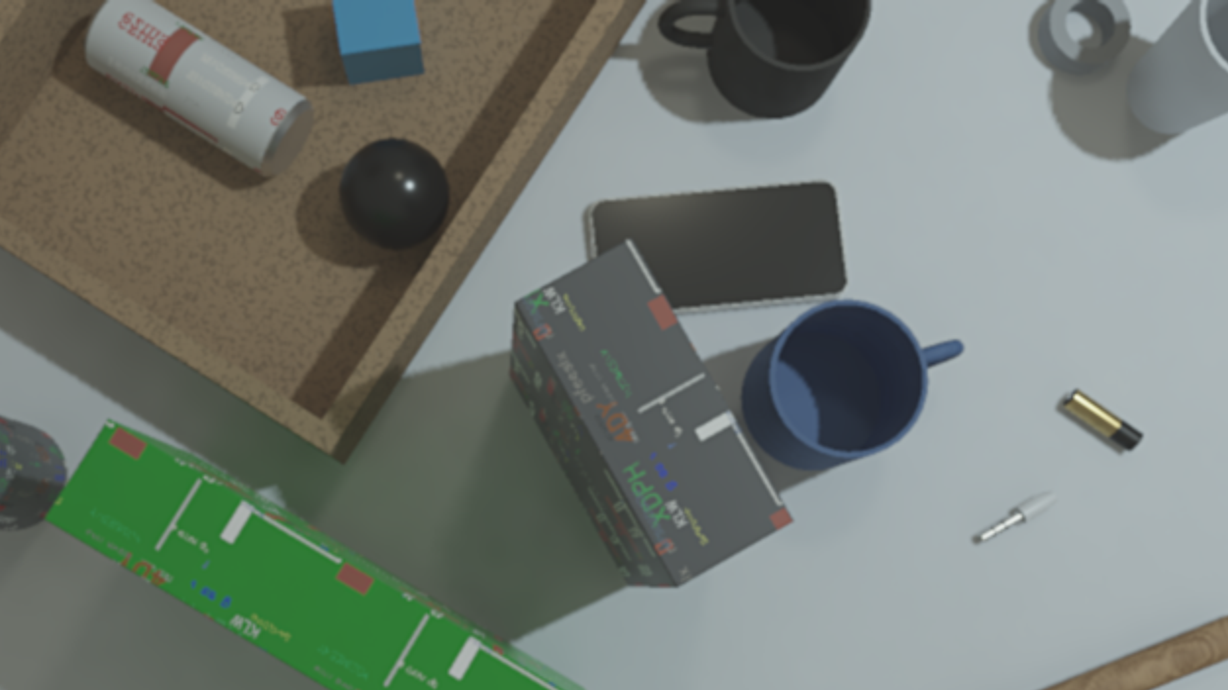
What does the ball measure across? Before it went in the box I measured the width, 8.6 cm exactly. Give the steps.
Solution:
True span = 8.6 cm, as given
No estimate is needed, so the answer is 8.6 cm.
